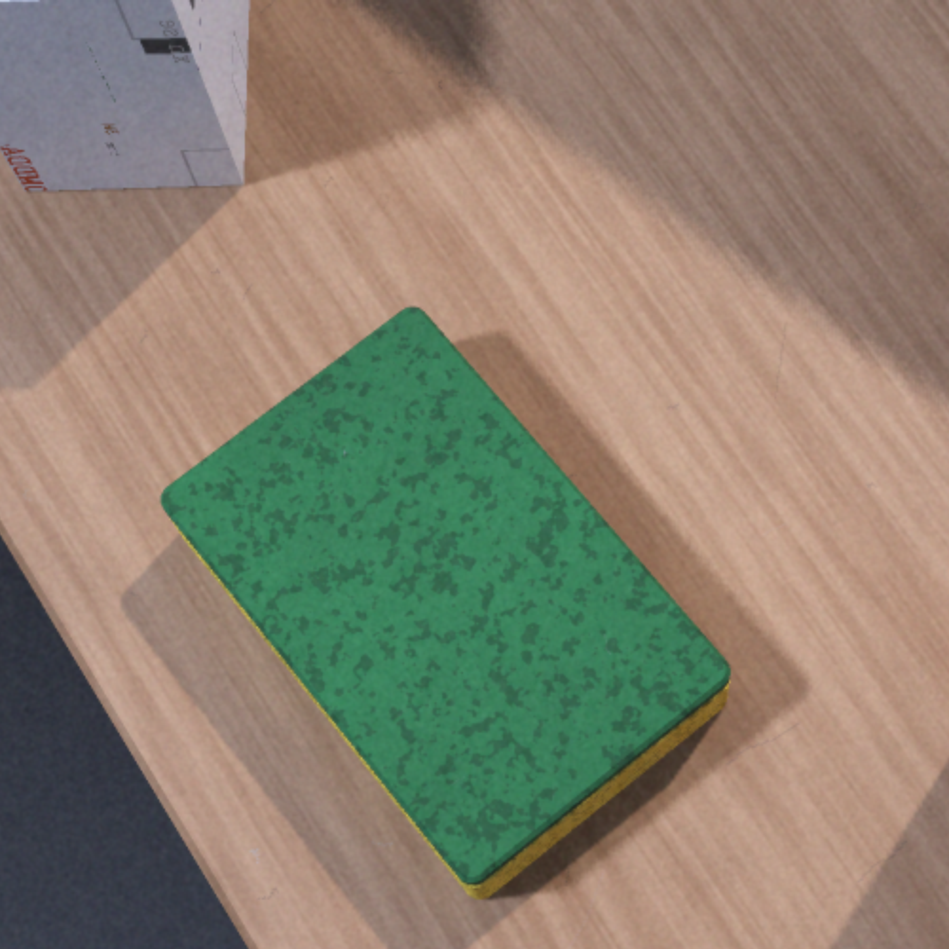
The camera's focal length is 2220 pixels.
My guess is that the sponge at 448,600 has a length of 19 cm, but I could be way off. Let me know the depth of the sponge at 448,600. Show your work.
Physical span ~ 11.5 cm
Endpoints: (291, 395), (612, 796)
Span in pixels = sqrt((612 - 291)**2 + (796 - 395)**2) = 514 px
Depth = focal length * physical span / span in pixels = 2220 * 11.5 / 514 = 49.7 cm
